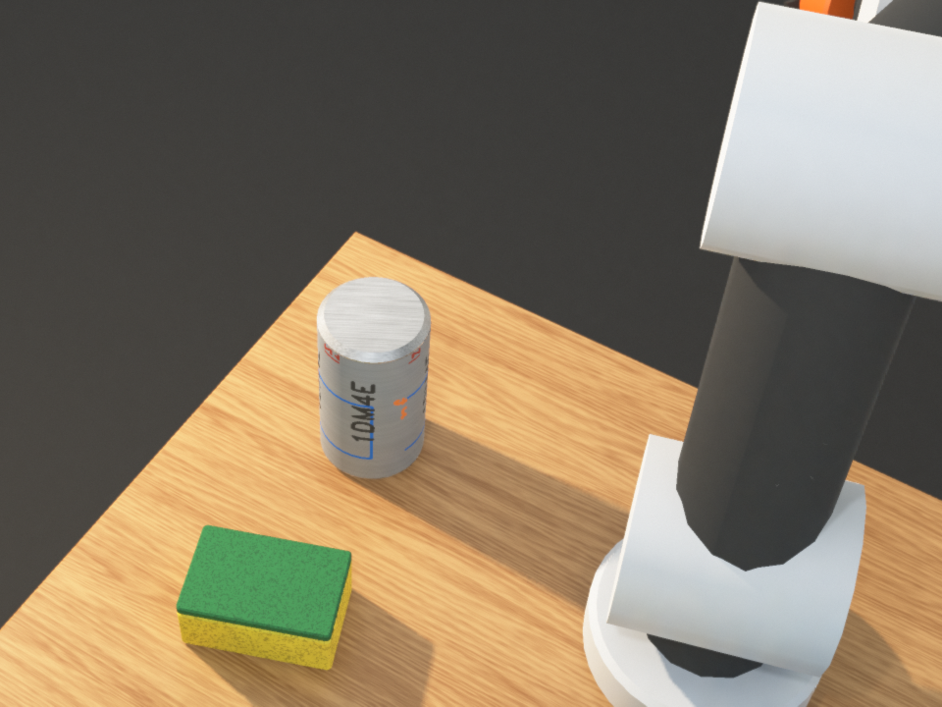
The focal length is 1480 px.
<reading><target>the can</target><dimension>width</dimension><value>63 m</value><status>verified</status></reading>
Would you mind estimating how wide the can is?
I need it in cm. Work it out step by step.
63 m can't be right, so I'll go by the picture.
Distance from the camera ≈ 86.6 cm
Edges: (319, 378), (427, 378)
Span in the image = 427 - 319 = 108 px
Actual span = distance from the camera · span in the image / focal length = 86.6 · 108 / 1480 = 6.3 cm
